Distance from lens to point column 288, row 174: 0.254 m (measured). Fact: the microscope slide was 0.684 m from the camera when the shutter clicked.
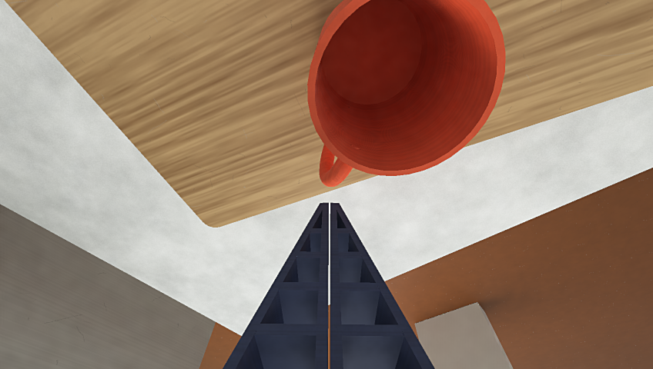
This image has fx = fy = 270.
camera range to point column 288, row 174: 0.254 m
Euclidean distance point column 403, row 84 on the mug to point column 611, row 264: 2.087 m
